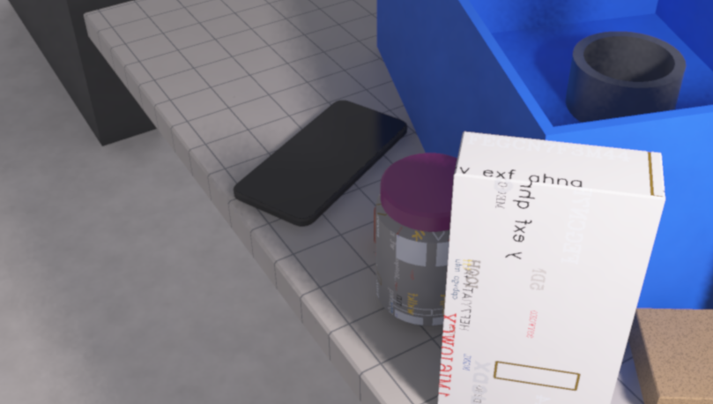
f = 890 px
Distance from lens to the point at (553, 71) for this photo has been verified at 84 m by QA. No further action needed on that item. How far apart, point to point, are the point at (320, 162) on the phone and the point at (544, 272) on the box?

About 30.8 centimetres, straight-line.

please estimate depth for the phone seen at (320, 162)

I'd say 72.4 centimetres.

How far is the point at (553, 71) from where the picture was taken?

Roughly 83.7 centimetres. The 84 m figure must have the wrong number or unit.

